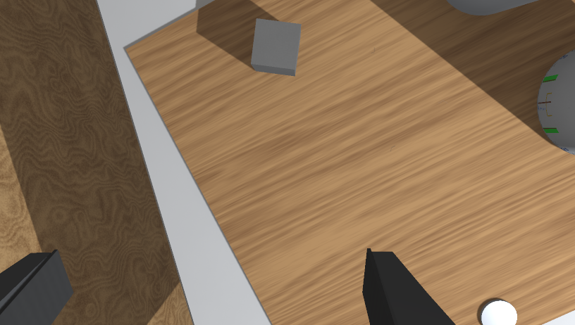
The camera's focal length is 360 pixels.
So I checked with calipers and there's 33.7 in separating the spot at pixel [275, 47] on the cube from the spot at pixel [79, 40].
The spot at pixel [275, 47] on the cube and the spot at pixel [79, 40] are 33.7 in apart.
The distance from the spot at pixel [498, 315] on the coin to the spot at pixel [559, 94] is 8 in.
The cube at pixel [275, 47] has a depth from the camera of 11.2 in.
